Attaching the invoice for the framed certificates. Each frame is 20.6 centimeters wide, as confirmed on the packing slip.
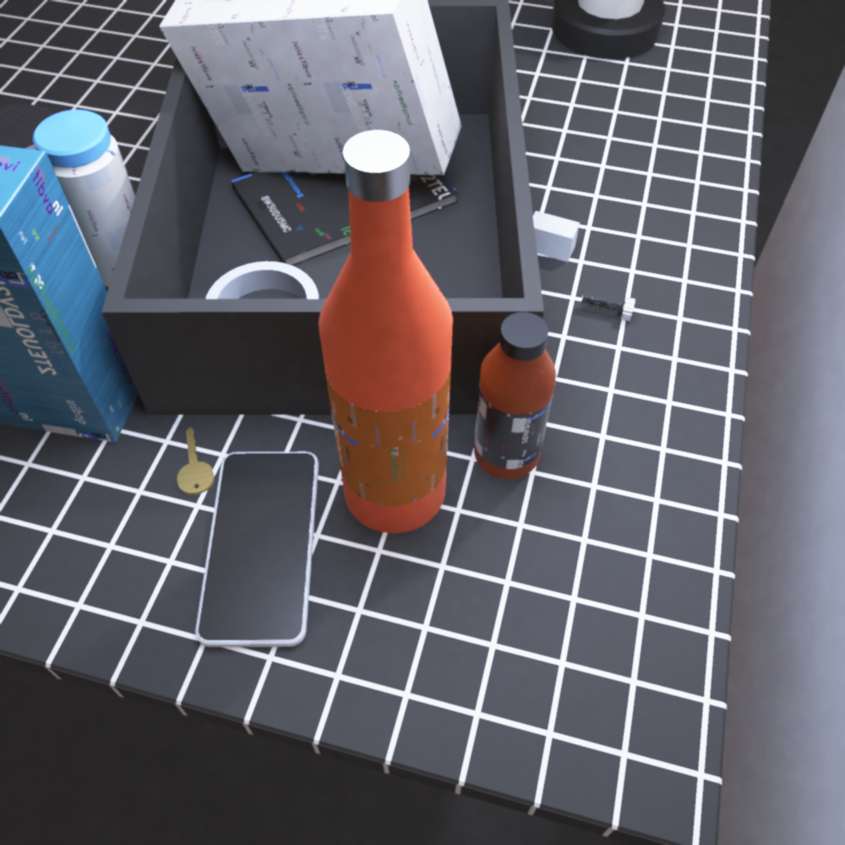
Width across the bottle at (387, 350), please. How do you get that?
Depth ~ 46.8 cm
Endpoints: (319, 331), (451, 331)
Size in pixels = 451 - 319 = 132 px
Focal length ~ 840 px
Physical size = depth * size in pixels / focal length = 46.8 * 132 / 840 = 7.4 cm
